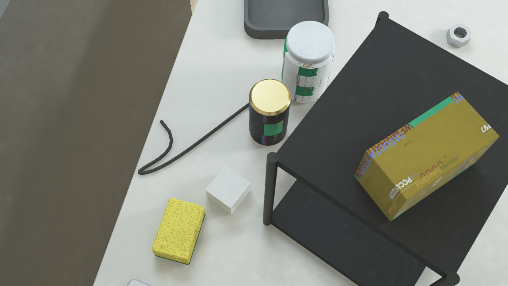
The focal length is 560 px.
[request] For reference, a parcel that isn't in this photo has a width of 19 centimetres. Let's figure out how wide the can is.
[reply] around 6.3 centimetres
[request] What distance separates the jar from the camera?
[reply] around 88.7 centimetres
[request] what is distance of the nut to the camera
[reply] around 106.8 centimetres
